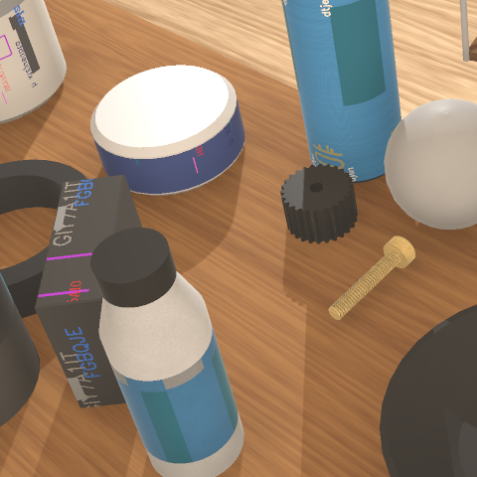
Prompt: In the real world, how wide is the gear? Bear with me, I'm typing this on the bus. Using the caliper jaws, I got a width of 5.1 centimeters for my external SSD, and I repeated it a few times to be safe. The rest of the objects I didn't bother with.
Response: 3.7 centimeters

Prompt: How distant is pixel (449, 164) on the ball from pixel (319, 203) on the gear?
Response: 7.6 centimeters

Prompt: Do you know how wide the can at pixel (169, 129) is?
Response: 8.3 centimeters

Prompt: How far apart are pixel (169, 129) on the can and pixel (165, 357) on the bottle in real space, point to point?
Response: 21.5 centimeters

